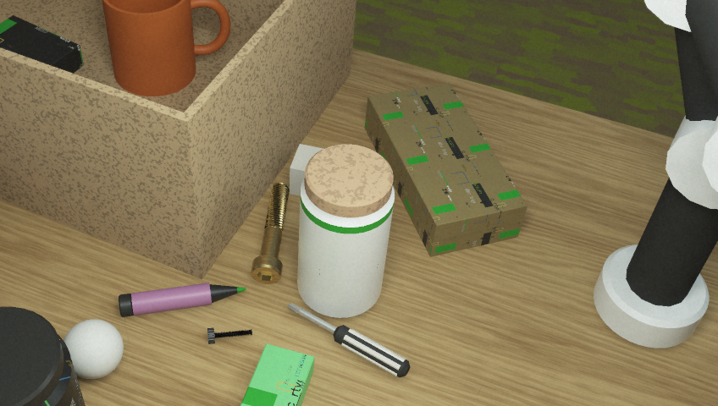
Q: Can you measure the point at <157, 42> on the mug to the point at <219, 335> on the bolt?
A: Looks like 0.299 metres.
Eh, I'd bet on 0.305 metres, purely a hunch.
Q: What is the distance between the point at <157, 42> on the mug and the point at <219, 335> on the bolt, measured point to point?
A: I get 0.299 metres.
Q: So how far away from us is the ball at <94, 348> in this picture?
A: 0.617 metres from the camera.
